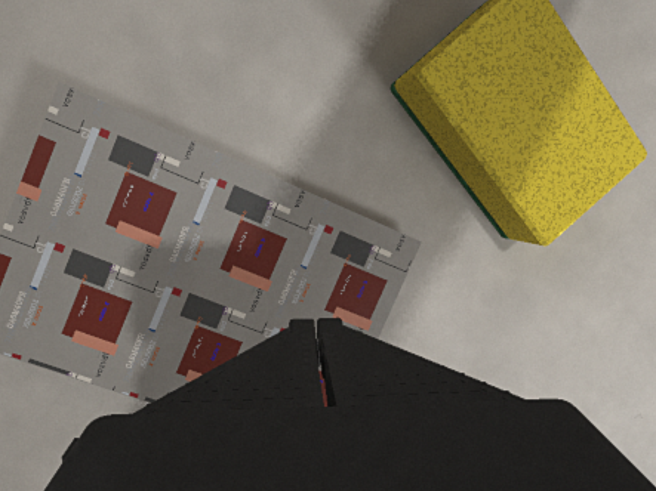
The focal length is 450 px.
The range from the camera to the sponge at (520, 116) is 8.4 inches.
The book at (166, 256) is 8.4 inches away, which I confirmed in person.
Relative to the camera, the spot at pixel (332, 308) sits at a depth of 9.2 inches.
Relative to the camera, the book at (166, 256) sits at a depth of 8.4 inches.
